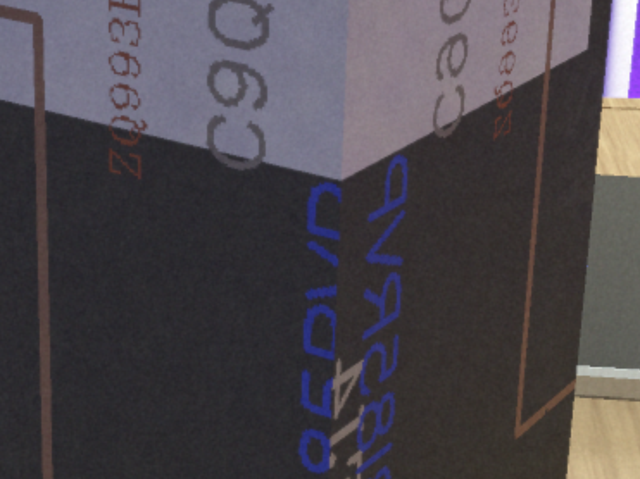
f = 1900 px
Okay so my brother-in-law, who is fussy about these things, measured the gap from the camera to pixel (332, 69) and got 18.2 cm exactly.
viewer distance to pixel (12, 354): 21.6 cm
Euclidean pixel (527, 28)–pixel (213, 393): 5.5 cm
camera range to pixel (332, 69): 18.2 cm
